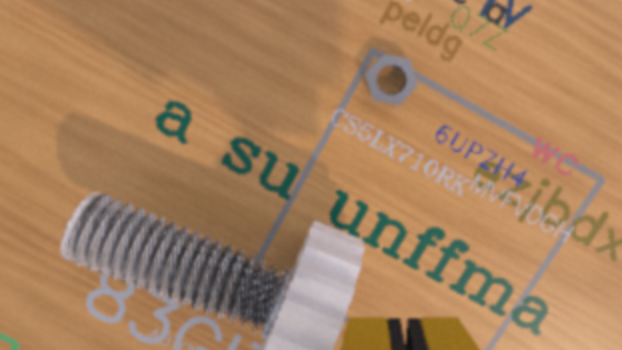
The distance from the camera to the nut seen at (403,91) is 15.5cm.
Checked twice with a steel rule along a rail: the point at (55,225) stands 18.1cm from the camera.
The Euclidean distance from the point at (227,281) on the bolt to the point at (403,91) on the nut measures 6.9cm.
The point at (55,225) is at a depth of 18.1cm.
